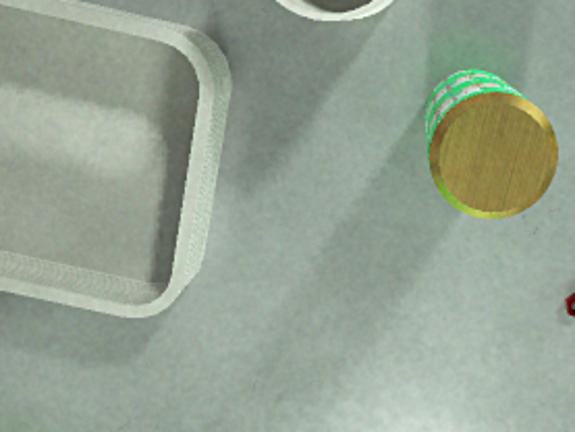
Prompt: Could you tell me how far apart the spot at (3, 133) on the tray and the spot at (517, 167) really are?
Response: about 31 cm

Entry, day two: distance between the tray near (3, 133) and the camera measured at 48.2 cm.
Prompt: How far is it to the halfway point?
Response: 24.1 cm

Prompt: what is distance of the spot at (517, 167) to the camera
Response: about 31 cm

